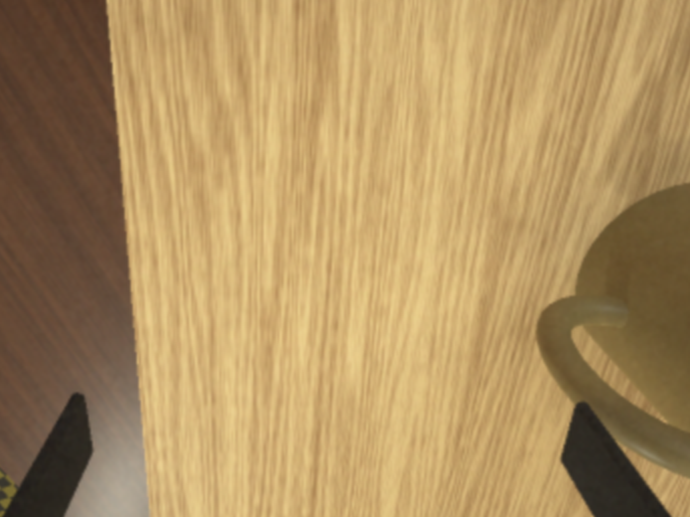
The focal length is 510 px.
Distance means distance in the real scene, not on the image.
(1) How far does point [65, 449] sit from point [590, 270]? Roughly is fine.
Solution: 18 centimetres.
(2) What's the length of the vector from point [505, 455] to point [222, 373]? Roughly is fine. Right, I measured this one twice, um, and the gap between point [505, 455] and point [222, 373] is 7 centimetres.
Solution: 7 centimetres.
